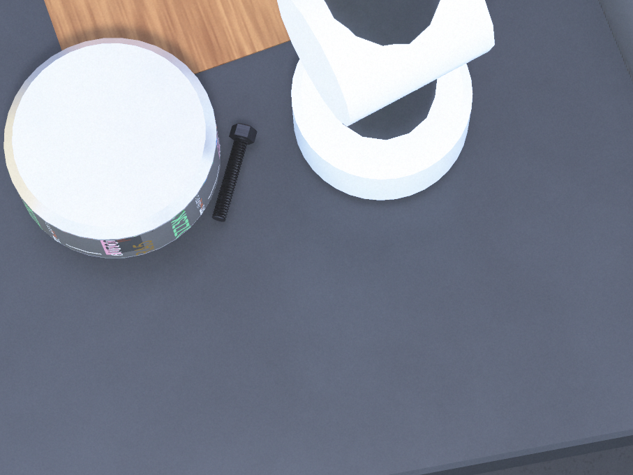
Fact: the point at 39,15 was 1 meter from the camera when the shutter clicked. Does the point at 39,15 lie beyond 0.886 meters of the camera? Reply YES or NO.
YES.
